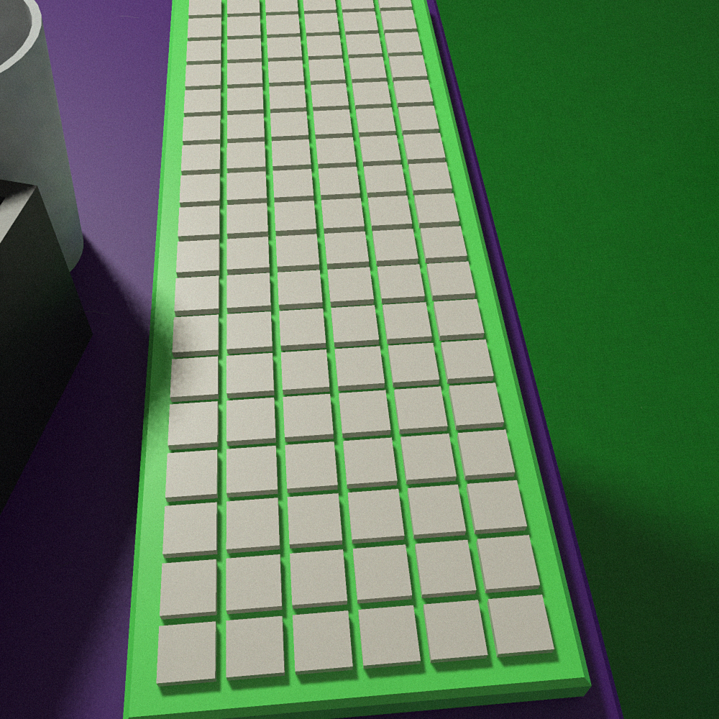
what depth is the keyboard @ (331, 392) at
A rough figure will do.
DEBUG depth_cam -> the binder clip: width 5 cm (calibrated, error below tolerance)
about 30 cm
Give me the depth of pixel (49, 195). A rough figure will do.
about 32 cm
